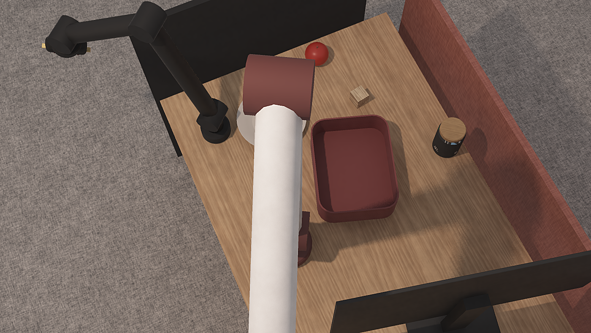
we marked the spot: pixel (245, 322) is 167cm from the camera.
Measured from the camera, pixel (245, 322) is 167cm away.
